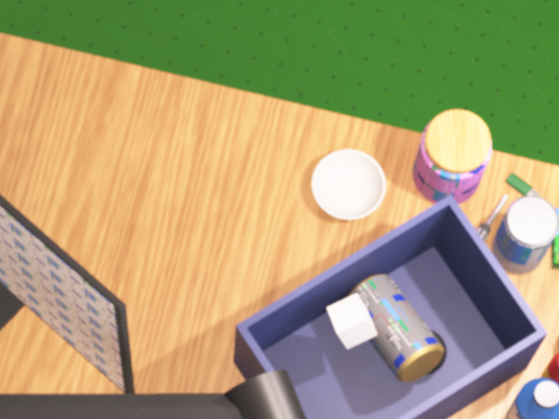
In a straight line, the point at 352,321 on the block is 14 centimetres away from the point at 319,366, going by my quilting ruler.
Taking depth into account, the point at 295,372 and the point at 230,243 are 18 centimetres apart.
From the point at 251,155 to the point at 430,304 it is 29 centimetres.
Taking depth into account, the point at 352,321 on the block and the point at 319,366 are 14 centimetres apart.
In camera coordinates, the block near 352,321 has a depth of 248 centimetres.
